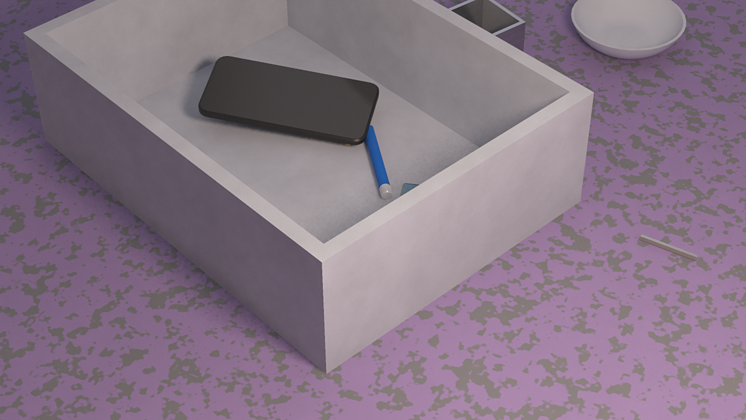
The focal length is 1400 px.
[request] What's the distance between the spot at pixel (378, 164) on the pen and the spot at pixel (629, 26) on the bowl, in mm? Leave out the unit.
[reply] 348
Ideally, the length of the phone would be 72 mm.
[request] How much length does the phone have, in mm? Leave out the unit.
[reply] 160
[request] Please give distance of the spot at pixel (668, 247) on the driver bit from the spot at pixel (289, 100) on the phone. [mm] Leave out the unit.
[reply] 375
